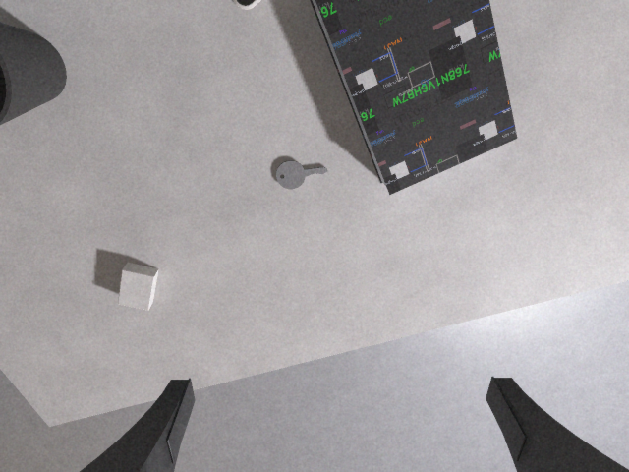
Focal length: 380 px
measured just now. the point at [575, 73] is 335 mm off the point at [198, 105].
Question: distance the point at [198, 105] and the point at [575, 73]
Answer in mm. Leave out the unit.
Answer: 335

